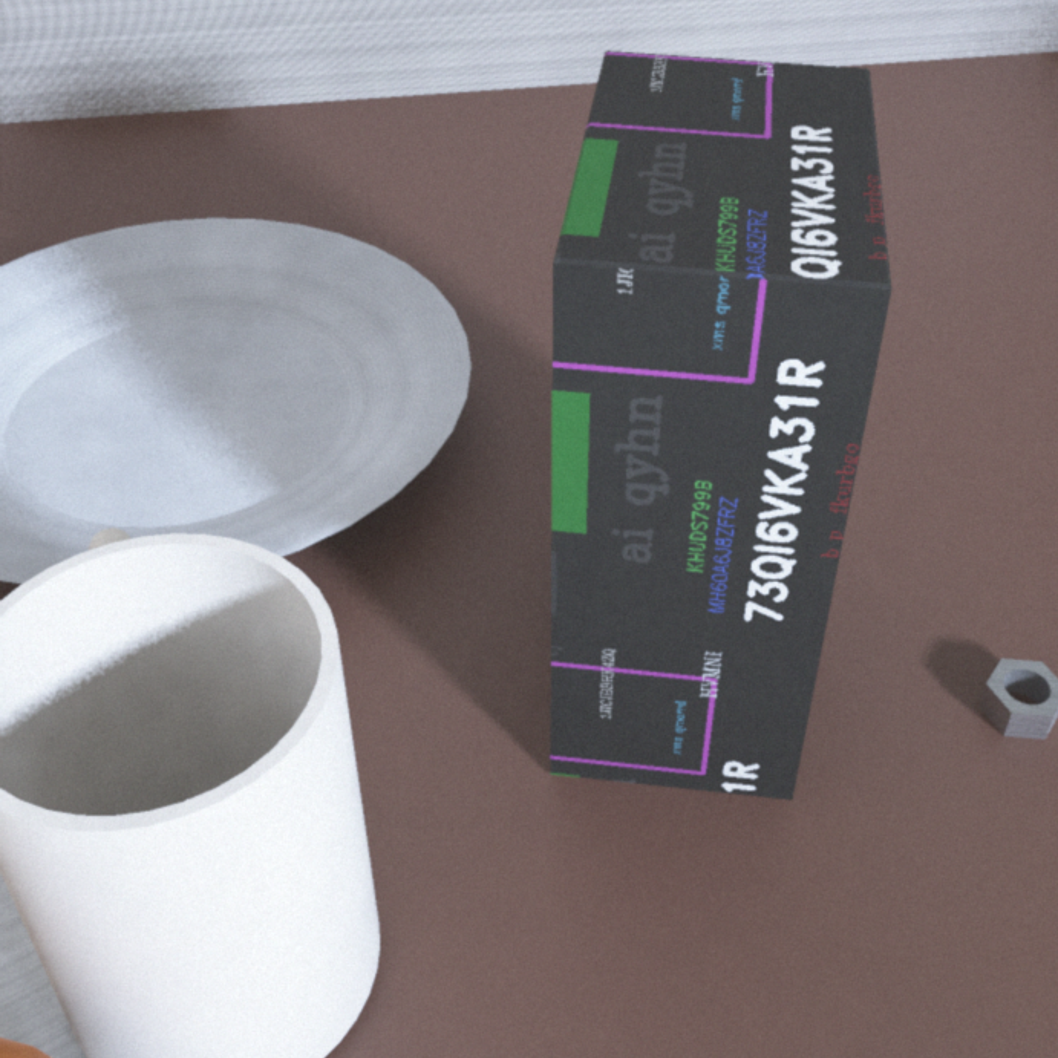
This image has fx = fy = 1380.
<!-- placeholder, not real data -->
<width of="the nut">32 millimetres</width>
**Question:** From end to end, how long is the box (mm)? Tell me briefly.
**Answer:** Looks like 183 millimetres.

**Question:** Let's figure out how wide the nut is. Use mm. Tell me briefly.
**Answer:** Around 20 millimetres across.

